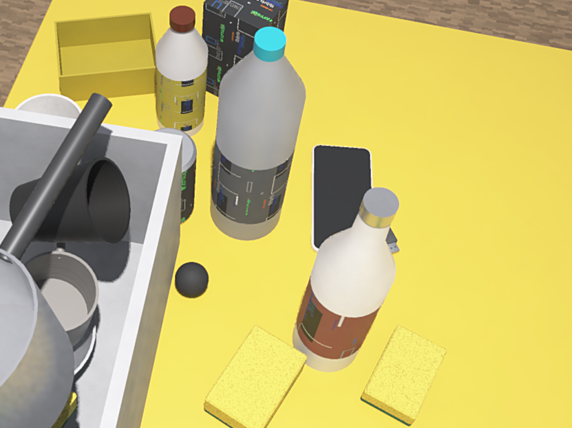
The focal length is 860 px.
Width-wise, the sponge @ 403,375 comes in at 5.9 centimeters.
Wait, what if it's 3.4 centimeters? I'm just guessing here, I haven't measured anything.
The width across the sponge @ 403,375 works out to 5.9 centimeters.
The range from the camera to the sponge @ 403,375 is 92.3 centimeters.
